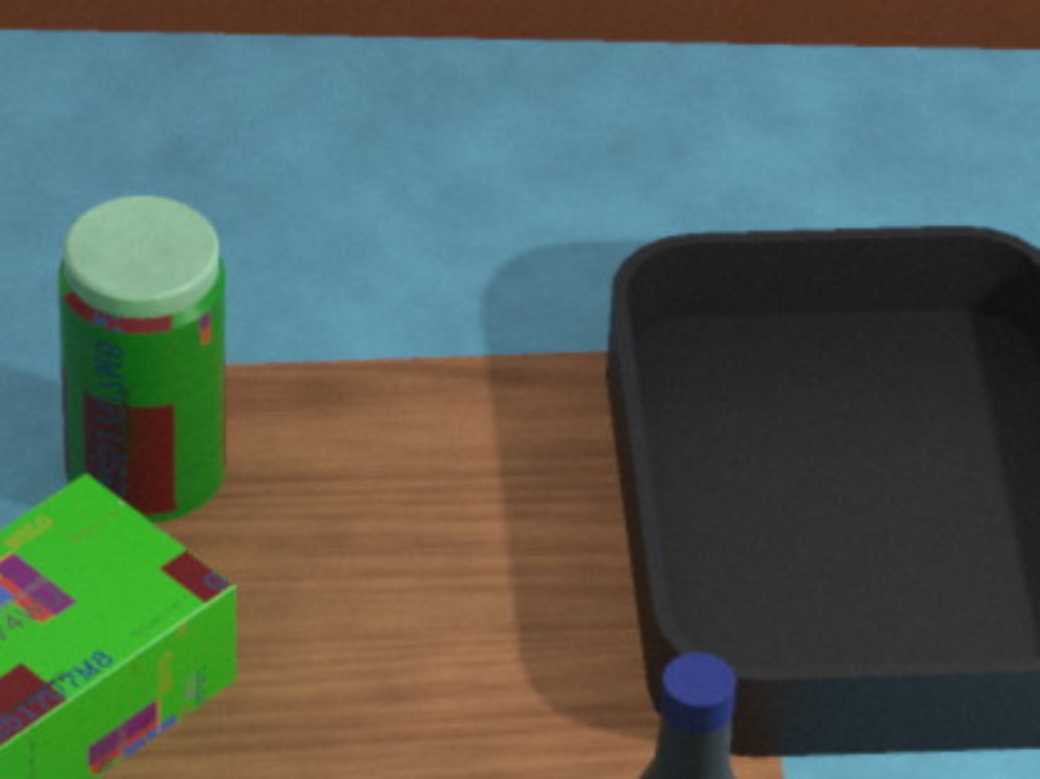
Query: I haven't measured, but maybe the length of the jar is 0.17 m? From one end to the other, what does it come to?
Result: The true length of the jar, not its pixel size, is 0.16 m.
